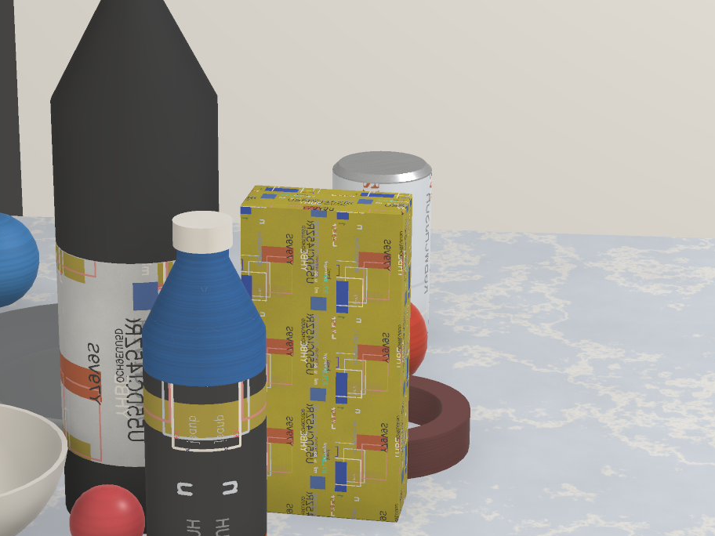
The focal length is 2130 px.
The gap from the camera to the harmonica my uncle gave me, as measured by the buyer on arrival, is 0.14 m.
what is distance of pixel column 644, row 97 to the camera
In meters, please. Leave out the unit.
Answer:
1.74
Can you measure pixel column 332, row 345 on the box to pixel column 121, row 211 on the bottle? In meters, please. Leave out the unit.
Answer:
0.14
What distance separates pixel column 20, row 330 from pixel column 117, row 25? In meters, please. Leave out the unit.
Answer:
0.38
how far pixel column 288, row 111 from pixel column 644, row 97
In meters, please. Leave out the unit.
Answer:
0.29
